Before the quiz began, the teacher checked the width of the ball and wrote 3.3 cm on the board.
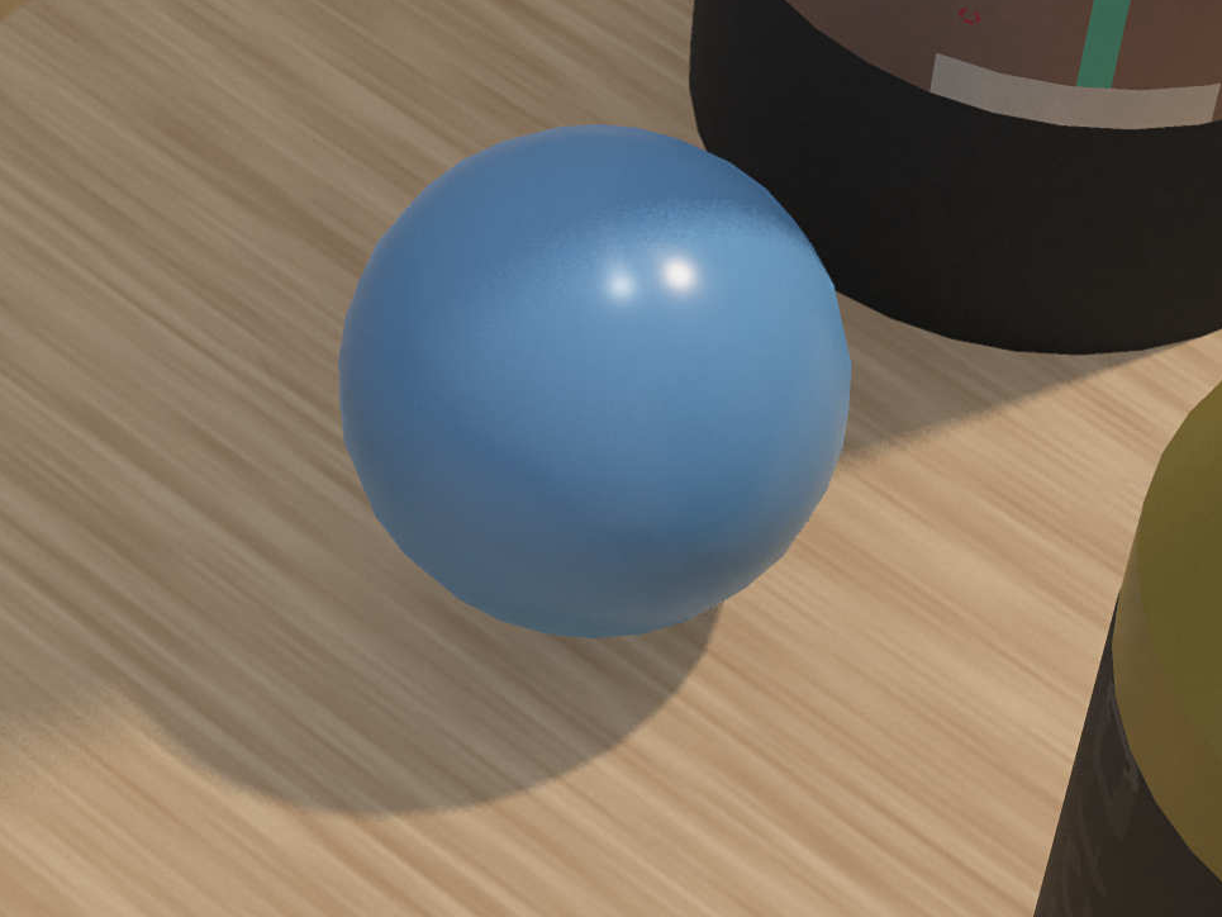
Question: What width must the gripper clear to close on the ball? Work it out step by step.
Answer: Physical size: about 3.3 cm, as given
So the width is 3.3 cm.
